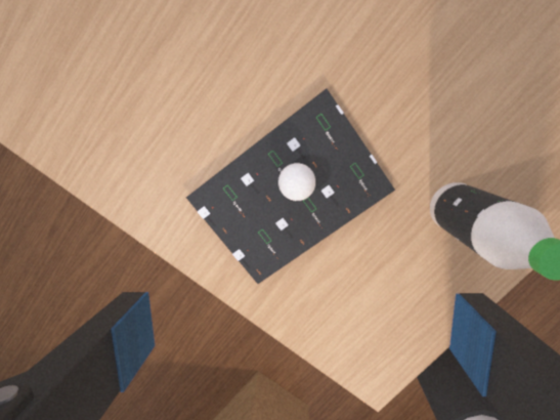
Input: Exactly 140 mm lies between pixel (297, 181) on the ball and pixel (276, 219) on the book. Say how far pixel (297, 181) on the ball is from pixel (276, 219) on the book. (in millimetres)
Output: 140
